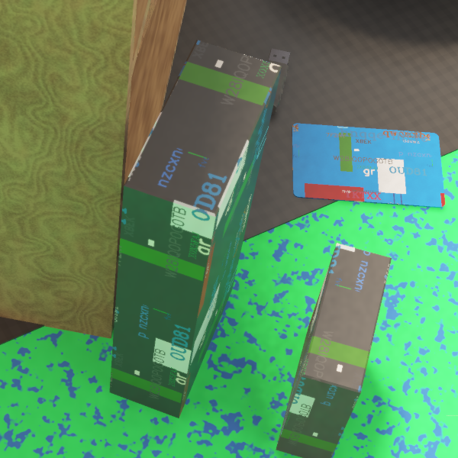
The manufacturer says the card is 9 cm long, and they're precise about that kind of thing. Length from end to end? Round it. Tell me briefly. The overall length of the card works out to 9 cm.
